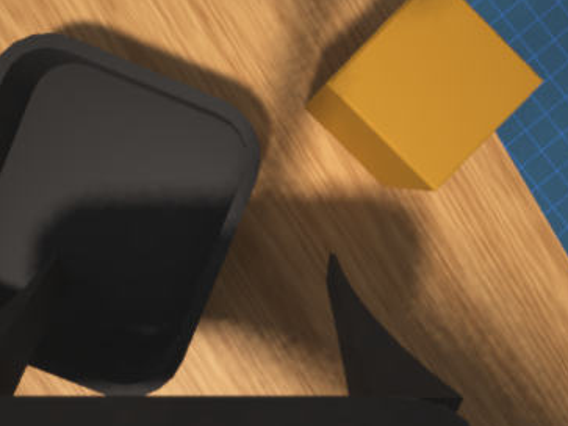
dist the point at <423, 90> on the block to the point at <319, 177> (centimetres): 6
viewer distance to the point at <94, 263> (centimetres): 16
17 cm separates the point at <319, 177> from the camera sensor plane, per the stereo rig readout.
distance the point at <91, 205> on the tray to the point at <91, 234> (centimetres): 1
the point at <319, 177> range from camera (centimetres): 17
